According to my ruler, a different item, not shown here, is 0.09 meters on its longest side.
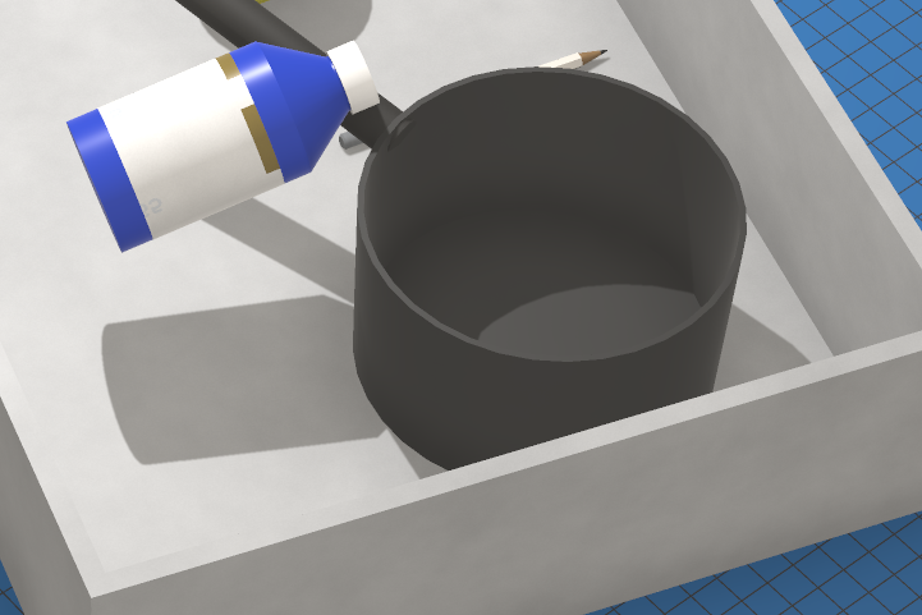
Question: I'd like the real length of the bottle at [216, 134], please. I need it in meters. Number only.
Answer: 0.13

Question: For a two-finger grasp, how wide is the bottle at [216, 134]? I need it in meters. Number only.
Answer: 0.06

